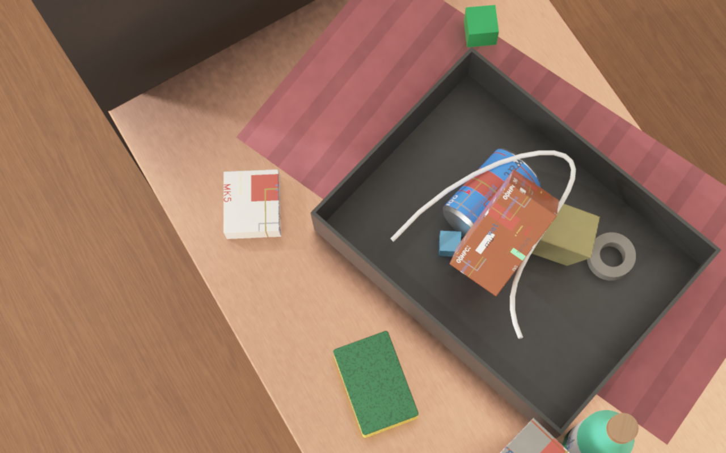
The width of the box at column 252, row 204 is 0.07 m.
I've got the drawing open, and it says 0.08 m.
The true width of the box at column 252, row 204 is 0.08 m.
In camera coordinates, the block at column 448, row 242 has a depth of 1.62 m.
